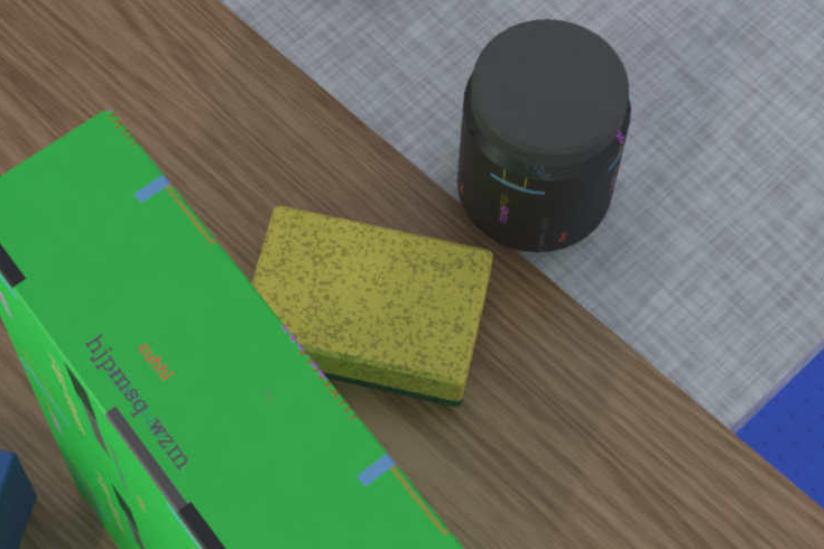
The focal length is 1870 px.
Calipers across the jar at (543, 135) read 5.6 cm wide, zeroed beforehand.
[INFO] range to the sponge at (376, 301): 65.5 cm.
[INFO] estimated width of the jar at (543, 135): 5.6 cm.
